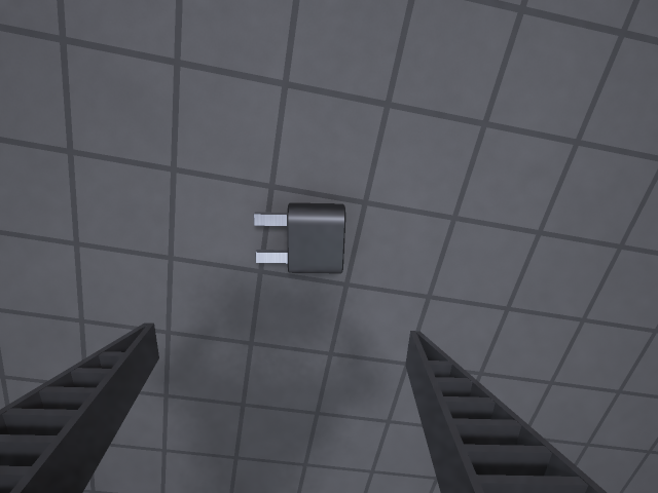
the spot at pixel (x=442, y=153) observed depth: 8.1 inches
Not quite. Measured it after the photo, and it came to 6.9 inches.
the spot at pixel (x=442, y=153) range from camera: 6.9 inches
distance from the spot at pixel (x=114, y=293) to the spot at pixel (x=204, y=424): 3.9 inches
